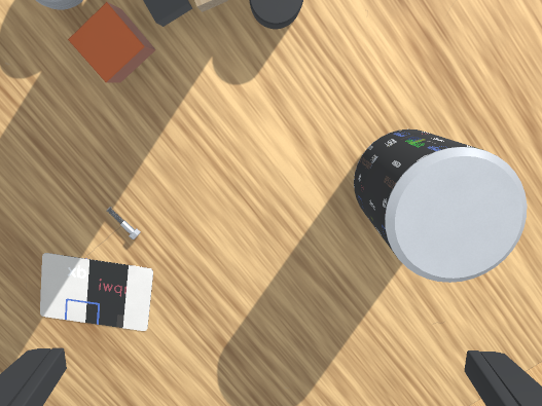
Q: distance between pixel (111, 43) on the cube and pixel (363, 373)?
310 mm
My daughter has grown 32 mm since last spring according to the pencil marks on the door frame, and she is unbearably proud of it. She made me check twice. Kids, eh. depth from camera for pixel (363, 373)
410 mm
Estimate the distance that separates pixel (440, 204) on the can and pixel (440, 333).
178 mm
